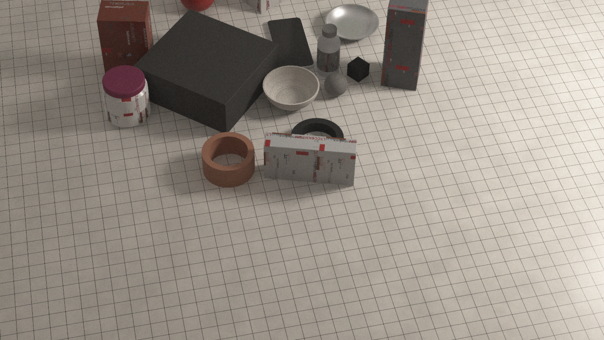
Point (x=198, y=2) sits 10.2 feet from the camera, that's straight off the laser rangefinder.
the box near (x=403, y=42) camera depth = 9.3 feet
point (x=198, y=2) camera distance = 10.2 feet
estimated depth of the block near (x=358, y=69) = 9.7 feet
